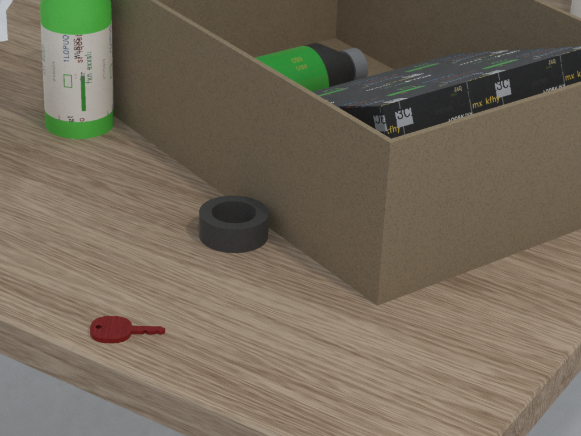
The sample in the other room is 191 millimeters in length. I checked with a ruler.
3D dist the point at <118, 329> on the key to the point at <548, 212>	321 millimeters
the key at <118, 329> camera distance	940 millimeters
